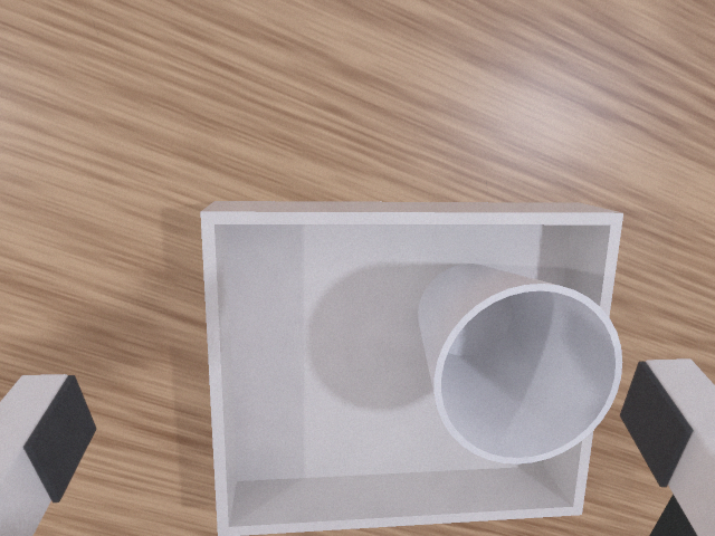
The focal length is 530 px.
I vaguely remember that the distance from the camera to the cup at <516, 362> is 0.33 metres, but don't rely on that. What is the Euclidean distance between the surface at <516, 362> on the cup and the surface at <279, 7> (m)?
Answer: Straight-line distance, the surface at <516, 362> on the cup to the surface at <279, 7>: 0.218 metres.
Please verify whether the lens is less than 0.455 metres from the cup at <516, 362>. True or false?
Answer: true
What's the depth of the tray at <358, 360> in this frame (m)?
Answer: The camera is separated from the tray at <358, 360> by 0.304 metres.
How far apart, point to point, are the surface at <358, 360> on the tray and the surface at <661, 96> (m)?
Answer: The Euclidean distance from the surface at <358, 360> on the tray to the surface at <661, 96> measures 0.222 metres.
